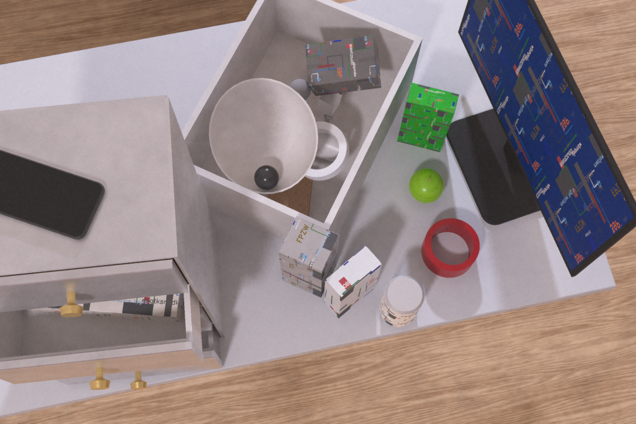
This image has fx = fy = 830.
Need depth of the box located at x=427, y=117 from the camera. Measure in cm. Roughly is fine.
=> 146 centimetres.
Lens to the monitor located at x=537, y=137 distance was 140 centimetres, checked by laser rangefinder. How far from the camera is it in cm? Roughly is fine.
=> 140 centimetres.
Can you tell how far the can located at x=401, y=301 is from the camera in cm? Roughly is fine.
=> 139 centimetres.
